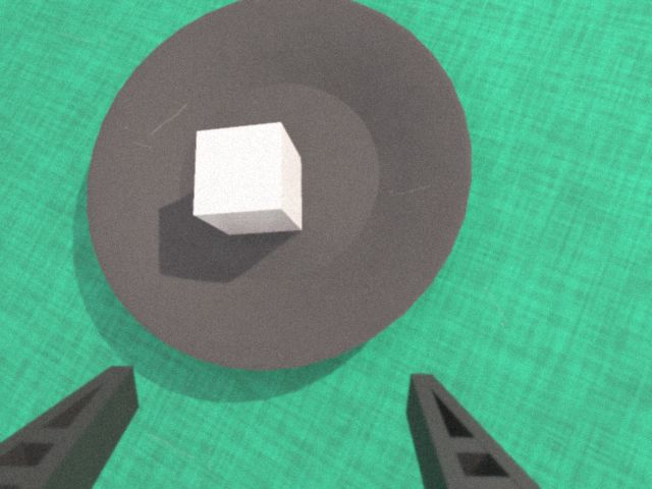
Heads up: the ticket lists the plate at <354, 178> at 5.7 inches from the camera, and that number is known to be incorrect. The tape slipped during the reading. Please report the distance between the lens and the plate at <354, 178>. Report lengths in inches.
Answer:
7.7 inches
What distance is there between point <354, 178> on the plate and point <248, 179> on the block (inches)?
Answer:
2.2 inches
